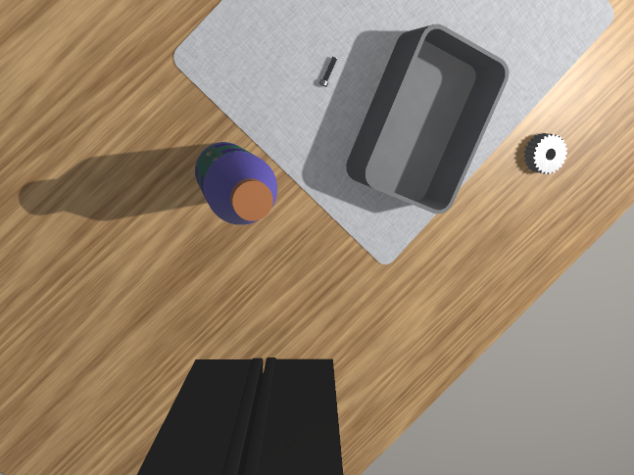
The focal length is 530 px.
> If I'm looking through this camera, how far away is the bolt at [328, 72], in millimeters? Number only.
547
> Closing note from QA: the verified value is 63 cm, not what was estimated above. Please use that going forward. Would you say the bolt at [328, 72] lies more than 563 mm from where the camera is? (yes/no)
Yes
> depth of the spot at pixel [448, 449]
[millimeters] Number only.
2113
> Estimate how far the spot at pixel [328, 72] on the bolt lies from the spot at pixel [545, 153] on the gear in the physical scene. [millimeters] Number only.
327
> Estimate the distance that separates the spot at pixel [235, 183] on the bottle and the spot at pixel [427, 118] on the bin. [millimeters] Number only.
326
